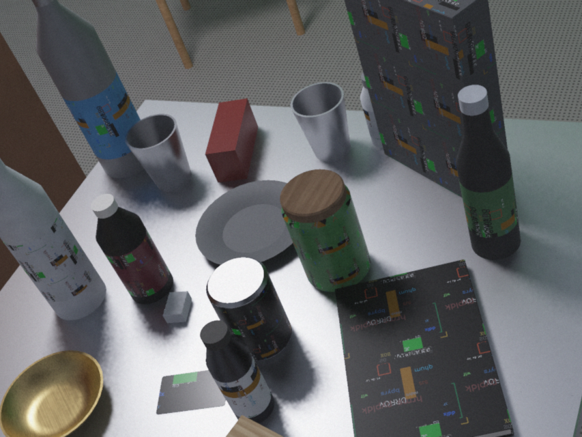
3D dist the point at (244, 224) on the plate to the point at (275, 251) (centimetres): 9.1
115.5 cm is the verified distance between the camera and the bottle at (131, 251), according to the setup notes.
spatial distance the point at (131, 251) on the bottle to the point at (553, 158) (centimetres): 59.9
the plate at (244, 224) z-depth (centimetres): 128
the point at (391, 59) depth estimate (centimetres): 112.5
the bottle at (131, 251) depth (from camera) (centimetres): 115.5
